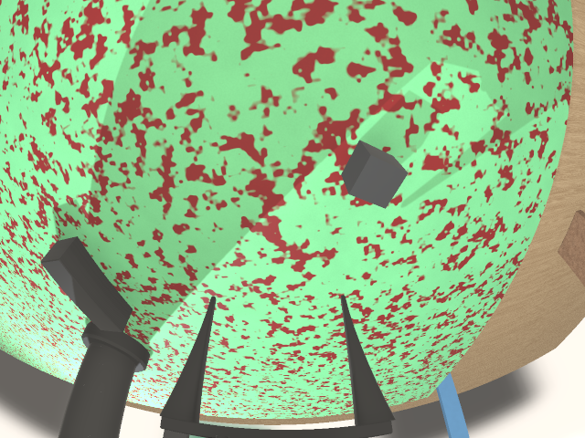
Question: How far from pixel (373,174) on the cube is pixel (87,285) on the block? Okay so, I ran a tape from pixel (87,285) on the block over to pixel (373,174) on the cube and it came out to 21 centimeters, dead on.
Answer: 21 centimeters

